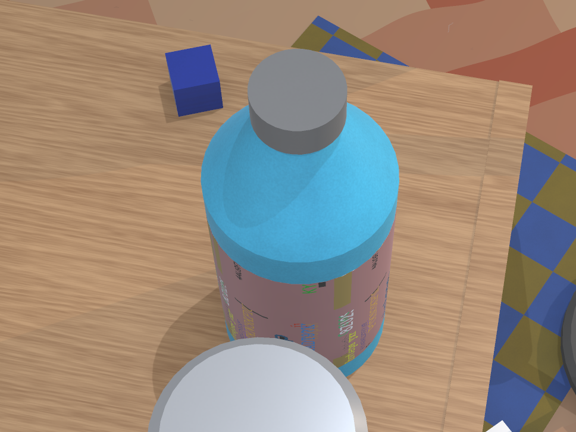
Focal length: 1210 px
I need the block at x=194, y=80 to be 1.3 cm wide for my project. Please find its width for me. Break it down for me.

Distance from the camera ≈ 53.6 cm
Opposite edges: (171, 84), (217, 75)
Span in pixels = √((217 − 171)² + (84 − 75)²) = 47 px
Physical span = distance from the camera × span in pixels / focal length = 53.6 × 47 / 1210 = 2.1 cm
